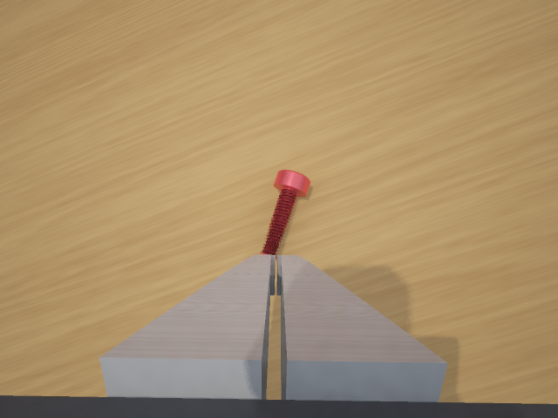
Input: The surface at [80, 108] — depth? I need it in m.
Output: 0.195
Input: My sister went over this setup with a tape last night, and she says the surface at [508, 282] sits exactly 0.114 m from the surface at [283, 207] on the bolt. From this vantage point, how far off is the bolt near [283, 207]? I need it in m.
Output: 0.141
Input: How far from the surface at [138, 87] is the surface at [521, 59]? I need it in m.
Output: 0.24
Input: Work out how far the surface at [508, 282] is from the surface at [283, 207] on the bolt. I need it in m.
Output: 0.114
